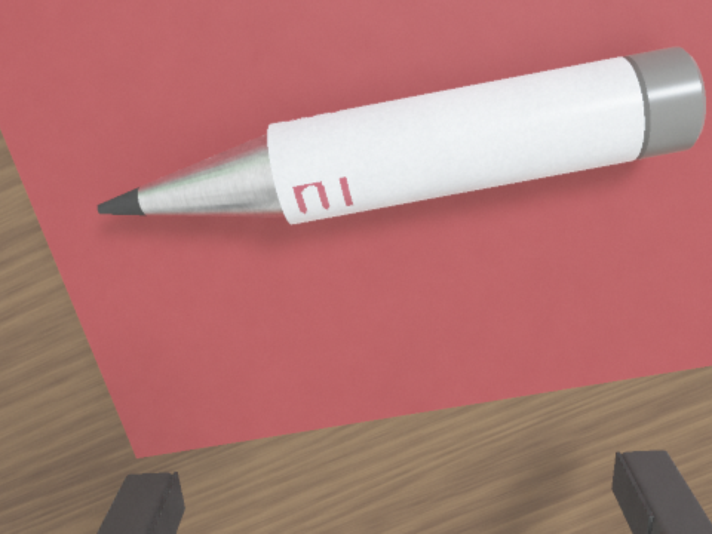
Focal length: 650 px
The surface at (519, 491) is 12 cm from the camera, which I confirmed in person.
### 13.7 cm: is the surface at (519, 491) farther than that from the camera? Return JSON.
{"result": false}

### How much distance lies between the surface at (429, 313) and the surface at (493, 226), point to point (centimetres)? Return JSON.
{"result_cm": 1.8}

